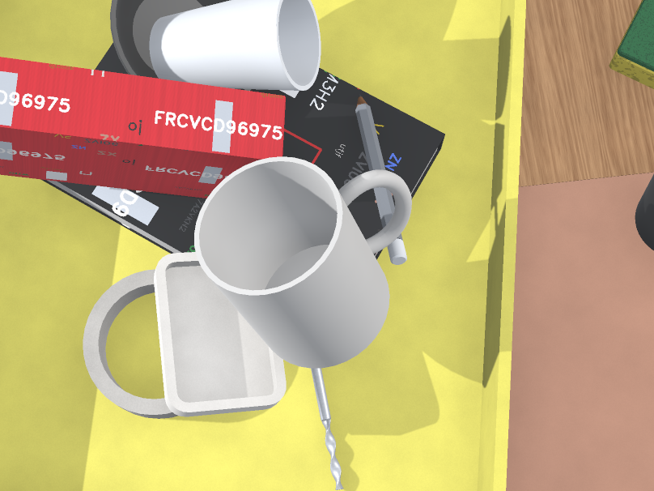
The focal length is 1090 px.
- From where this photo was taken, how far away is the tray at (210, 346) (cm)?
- 68.5 cm
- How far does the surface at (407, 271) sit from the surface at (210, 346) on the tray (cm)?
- 15 cm
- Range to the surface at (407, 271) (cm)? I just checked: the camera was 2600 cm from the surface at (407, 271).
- I think there's been a mix-up: it looks like 74.6 cm, not 2600 cm.
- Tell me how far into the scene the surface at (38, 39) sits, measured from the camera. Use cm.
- 79.1 cm
